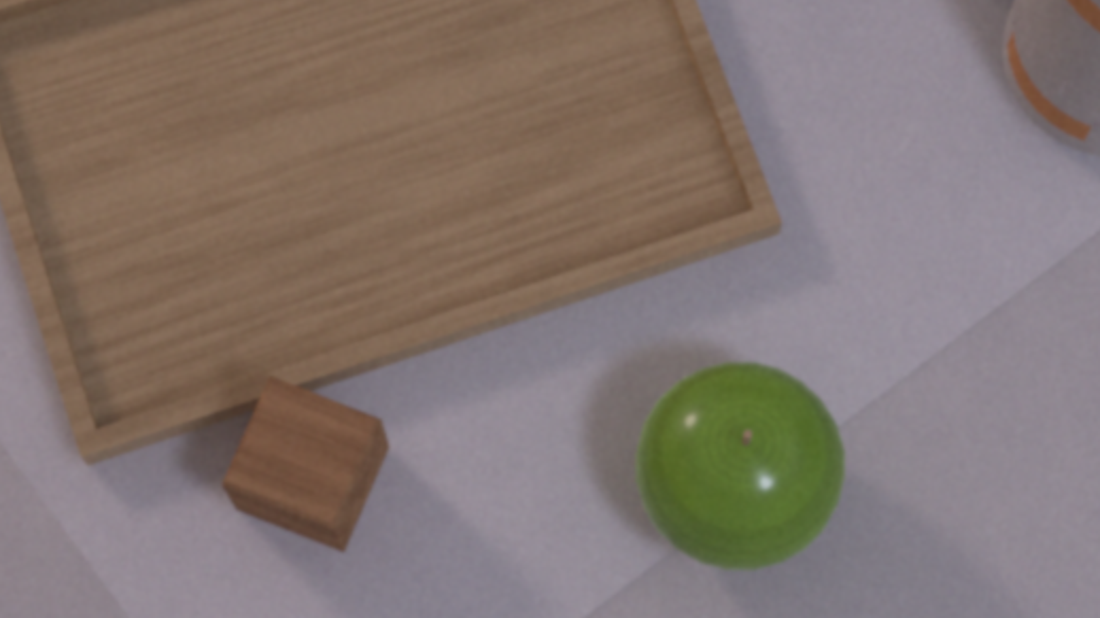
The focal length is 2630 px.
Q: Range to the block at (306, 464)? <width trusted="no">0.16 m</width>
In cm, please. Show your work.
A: Actual size ~ 4.5 cm
Endpoints: (242, 436), (371, 491)
Size in pixels = sqrt((371 - 242)**2 + (491 - 436)**2) = 140 px
Depth = focal length * actual size / size in pixels = 2630 * 4.5 / 140 = 84.5 cm
